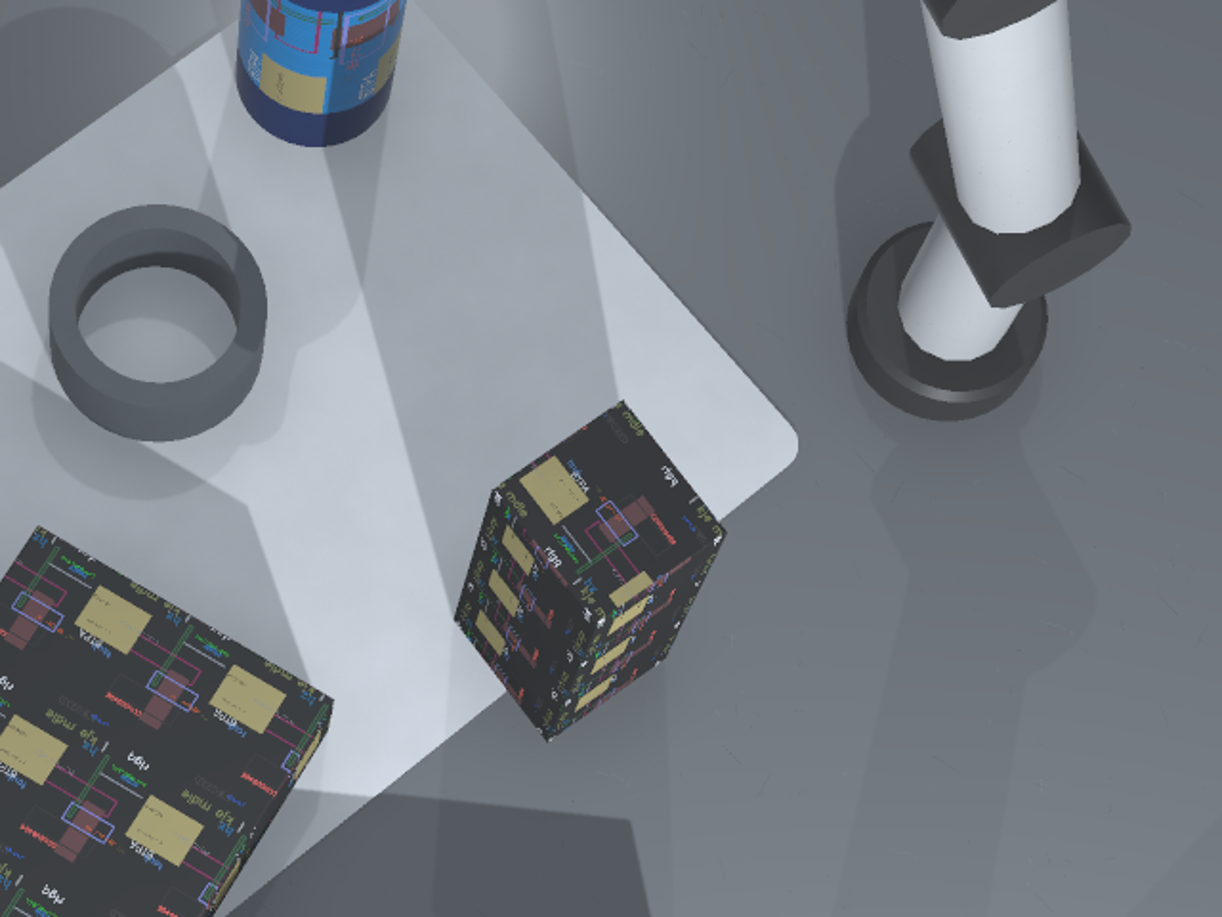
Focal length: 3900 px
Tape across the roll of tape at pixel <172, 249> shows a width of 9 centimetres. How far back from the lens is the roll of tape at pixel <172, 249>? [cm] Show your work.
Physical size = 9.0 cm (your figure)
Endpoints: (50, 322), (266, 322)
Apparent size = 266 - 50 = 216 px
Depth = focal length * physical size / apparent size = 3900 * 9.0 / 216 = 162.5 cm
